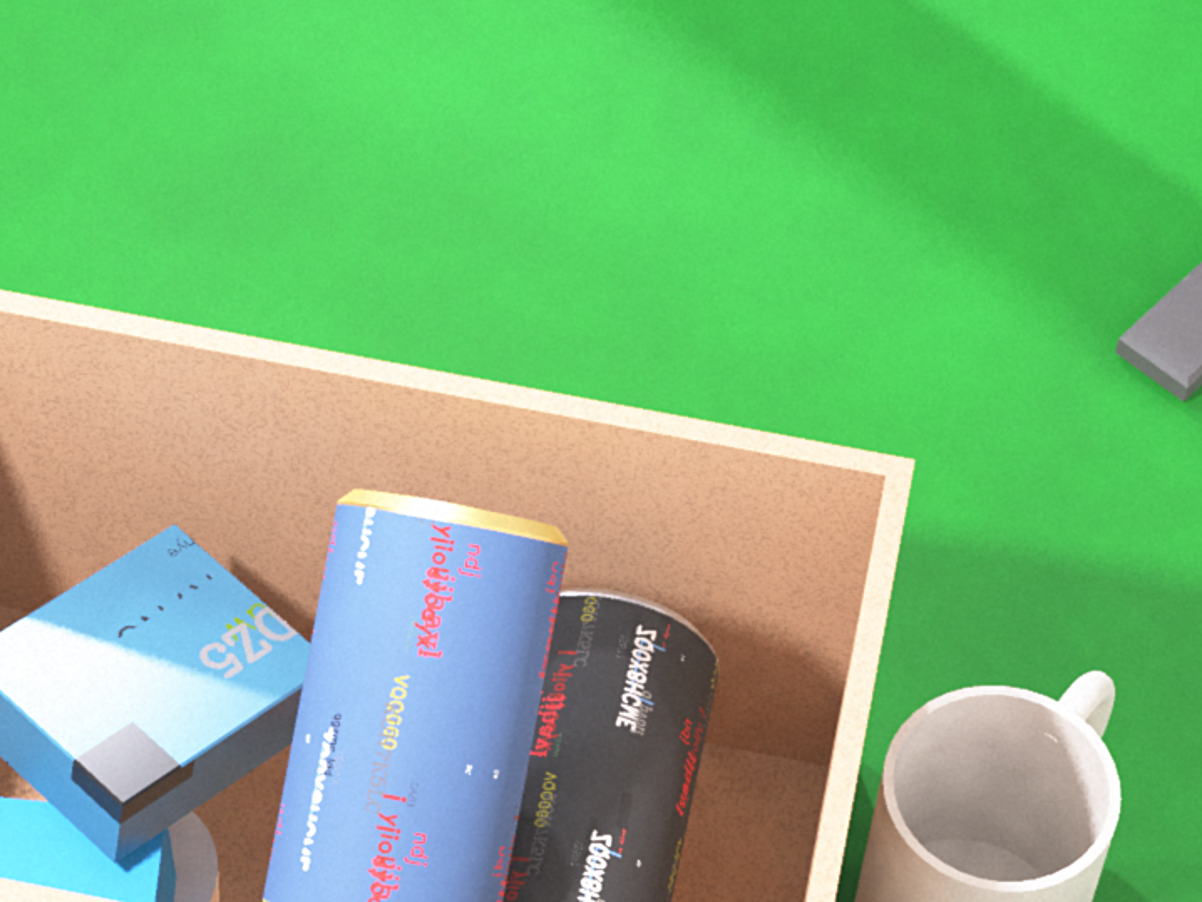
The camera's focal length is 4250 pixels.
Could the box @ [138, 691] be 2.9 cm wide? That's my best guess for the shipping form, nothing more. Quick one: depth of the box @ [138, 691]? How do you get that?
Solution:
Actual size: about 9.1 cm
Endpoints: (18, 773), (265, 606)
Size in the image = sqrt((265 - 18)^2 + (773 - 606)^2) = 298 px
Distance = focal length * actual size / size in the image = 4250 * 9.1 / 298 = 129.8 cm
